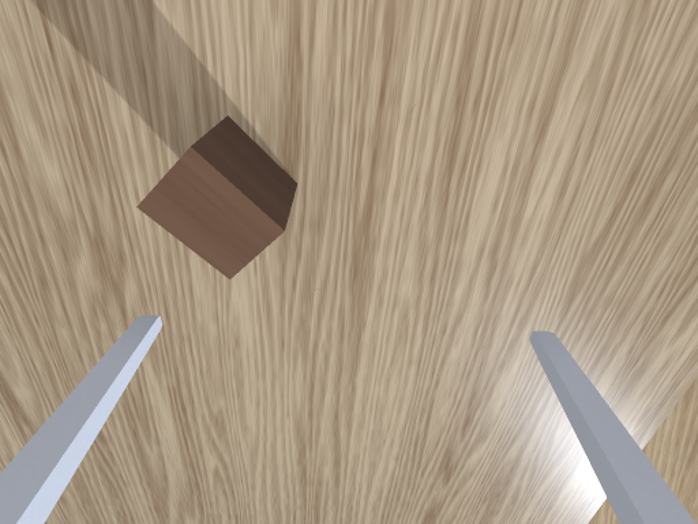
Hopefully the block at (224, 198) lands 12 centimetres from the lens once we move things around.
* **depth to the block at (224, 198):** 11 centimetres
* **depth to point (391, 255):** 16 centimetres
